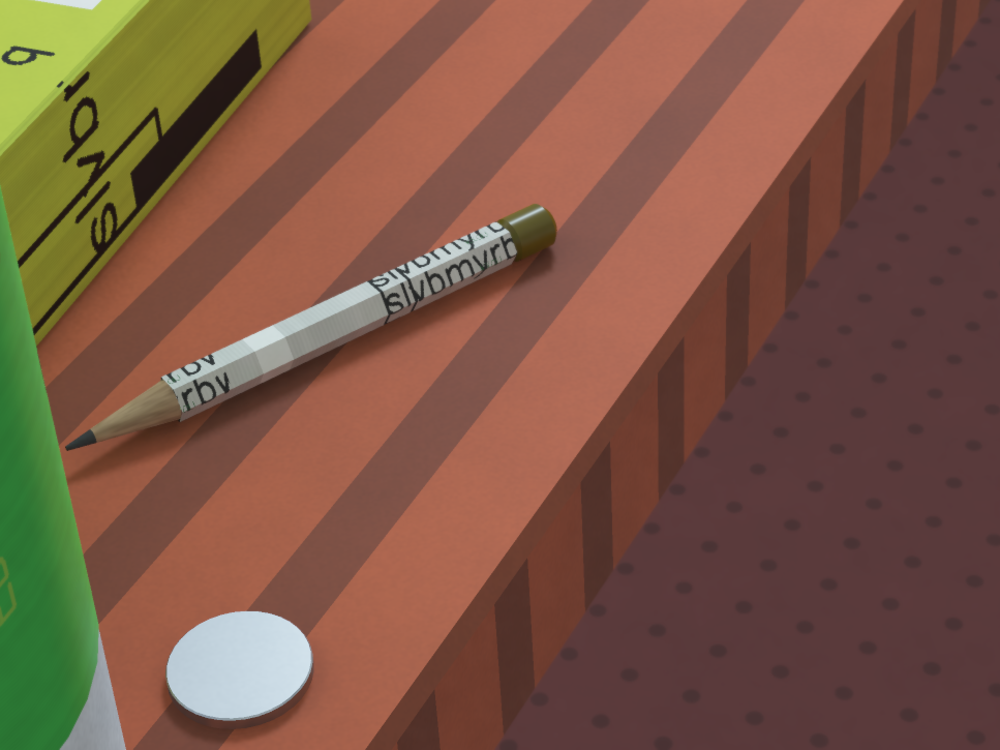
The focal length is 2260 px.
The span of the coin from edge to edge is 1.9 centimetres.
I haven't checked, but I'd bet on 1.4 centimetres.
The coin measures 1.9 centimetres across.
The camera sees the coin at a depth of 28.7 centimetres.
